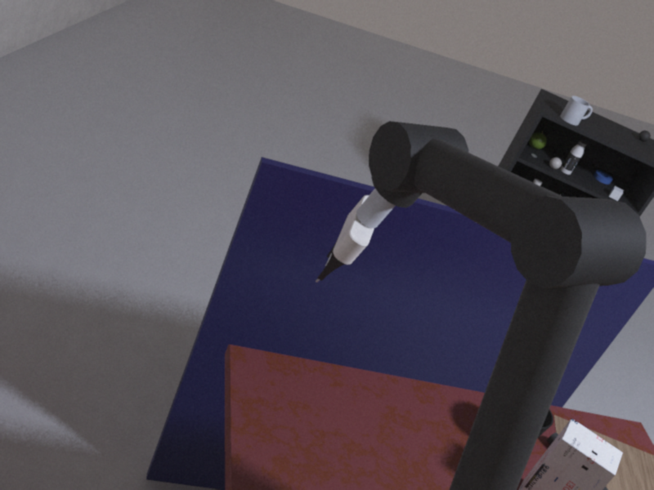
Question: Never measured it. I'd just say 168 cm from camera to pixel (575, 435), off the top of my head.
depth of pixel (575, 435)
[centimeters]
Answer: ~126 cm.

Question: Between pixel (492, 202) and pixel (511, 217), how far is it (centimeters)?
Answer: ~4 cm.

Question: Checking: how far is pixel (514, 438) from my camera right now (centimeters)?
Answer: ~96 cm.

